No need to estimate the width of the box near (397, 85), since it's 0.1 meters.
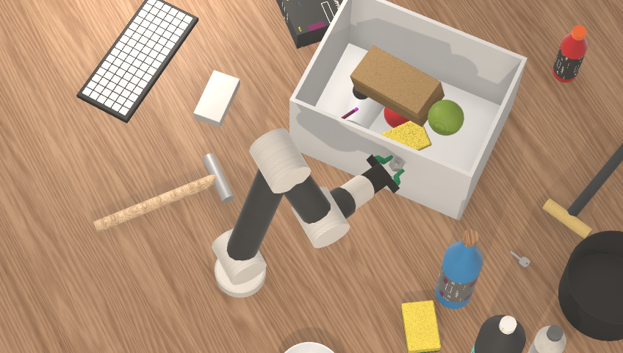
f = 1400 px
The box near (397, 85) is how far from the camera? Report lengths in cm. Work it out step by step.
True size = 10.0 cm (from the question)
Opposite edges: (385, 106), (409, 64)
Apparent size = sqrt((409 - 385)**2 + (106 - 64)**2) = 48 px
Depth = focal length * true size / apparent size = 1400 * 10.0 / 48 = 291.7 cm
